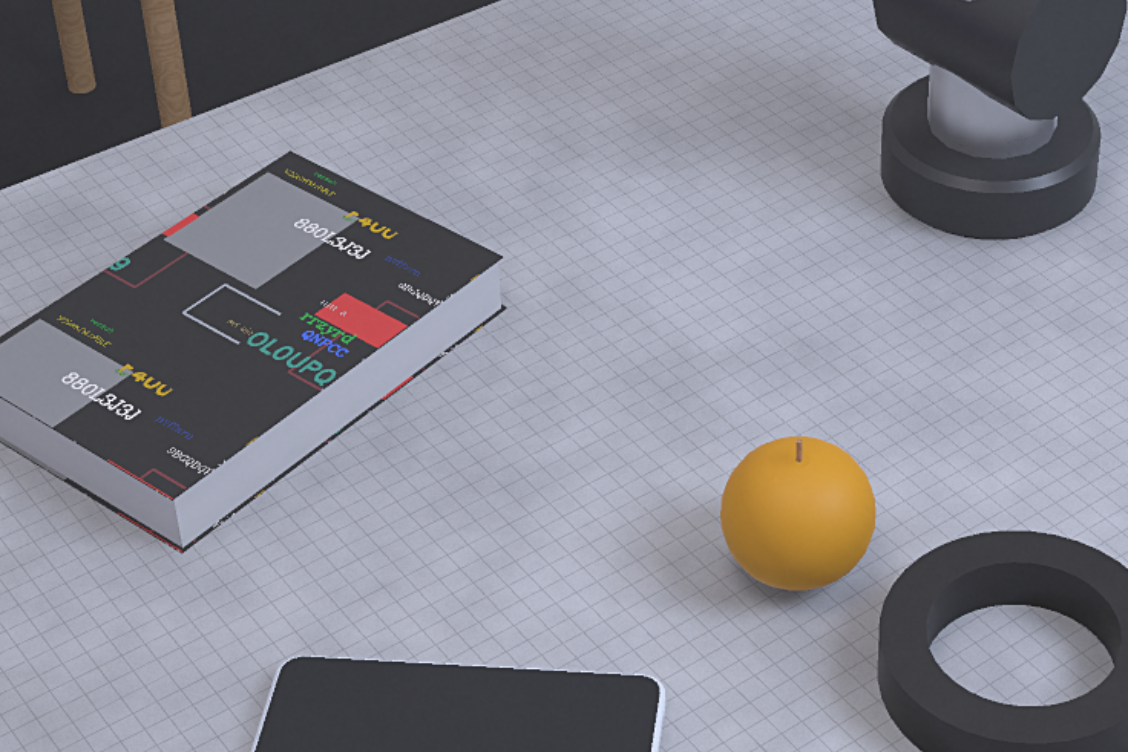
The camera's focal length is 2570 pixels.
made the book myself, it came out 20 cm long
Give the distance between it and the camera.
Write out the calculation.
True span: about 20.0 cm, as given
Opposite edges: (51, 472), (403, 206)
Apparent span = sqrt((403 - 51)^2 + (472 - 206)^2) = 441 px
Depth = focal length * true span / apparent span = 2570 * 20.0 / 441 = 116.6 cm
